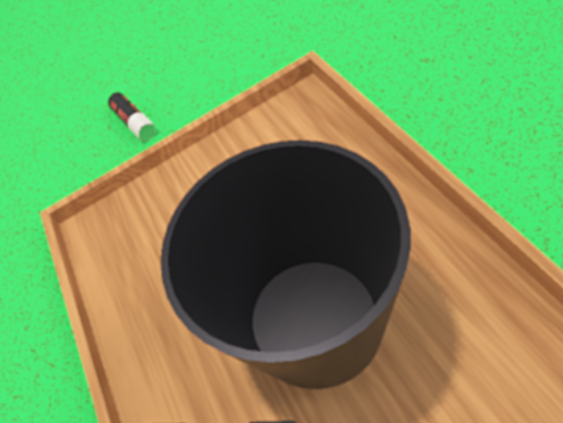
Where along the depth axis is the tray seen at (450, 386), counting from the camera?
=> roughly 8.9 inches
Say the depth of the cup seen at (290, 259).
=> roughly 10.3 inches
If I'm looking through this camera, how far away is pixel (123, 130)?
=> roughly 14.2 inches
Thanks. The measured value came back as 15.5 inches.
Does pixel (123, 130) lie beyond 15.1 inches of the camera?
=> yes
